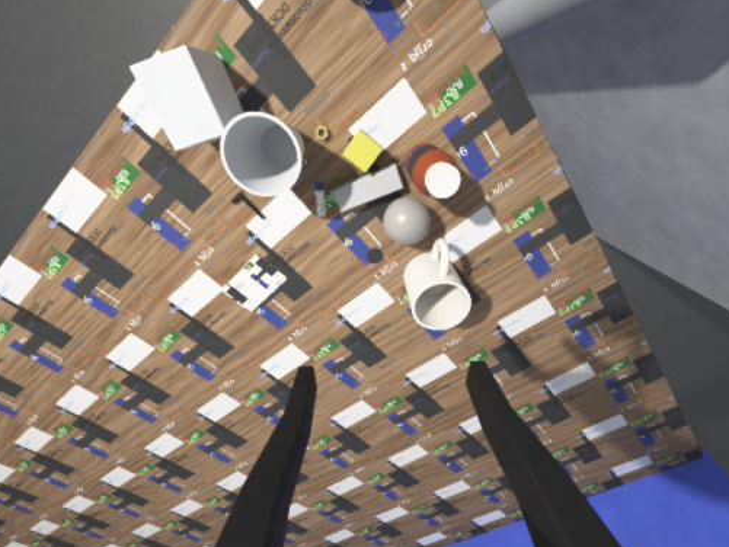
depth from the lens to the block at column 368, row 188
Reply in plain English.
About 36.4 centimetres from the camera.
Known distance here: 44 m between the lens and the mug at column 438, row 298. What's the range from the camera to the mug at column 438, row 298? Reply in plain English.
About 44.1 centimetres, going by the photo. Is 44 m a typo?
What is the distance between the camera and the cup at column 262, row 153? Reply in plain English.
About 35.6 centimetres.
